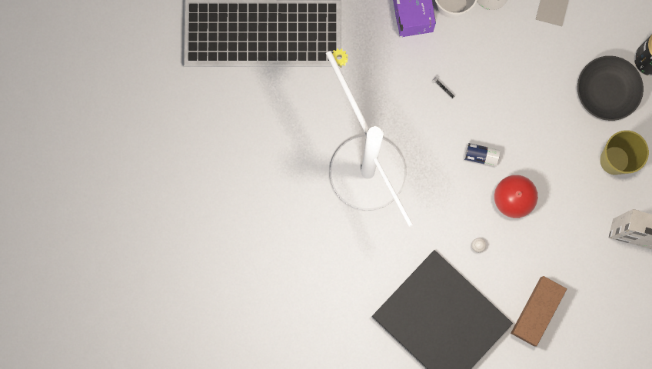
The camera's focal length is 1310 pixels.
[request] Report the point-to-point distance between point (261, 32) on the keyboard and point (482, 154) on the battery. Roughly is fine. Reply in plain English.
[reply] As the crow flies, point (261, 32) on the keyboard to point (482, 154) on the battery is 0.5 meters.
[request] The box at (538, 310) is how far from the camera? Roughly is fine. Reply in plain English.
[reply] The distance from the camera to the box at (538, 310) is 2.4 meters.
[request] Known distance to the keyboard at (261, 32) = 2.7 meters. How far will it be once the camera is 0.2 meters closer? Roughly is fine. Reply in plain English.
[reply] It works out to 2.5 meters.
